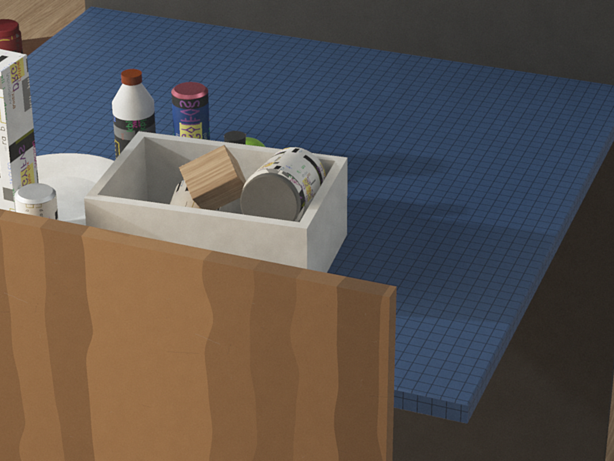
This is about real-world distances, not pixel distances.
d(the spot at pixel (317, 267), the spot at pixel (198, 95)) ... 0.37 metres
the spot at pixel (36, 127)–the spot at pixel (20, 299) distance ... 0.96 metres
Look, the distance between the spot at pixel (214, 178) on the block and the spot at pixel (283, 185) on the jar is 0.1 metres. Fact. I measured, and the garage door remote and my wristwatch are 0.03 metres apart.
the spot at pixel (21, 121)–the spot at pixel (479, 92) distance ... 0.88 metres
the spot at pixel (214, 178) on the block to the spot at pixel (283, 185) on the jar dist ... 0.1 metres
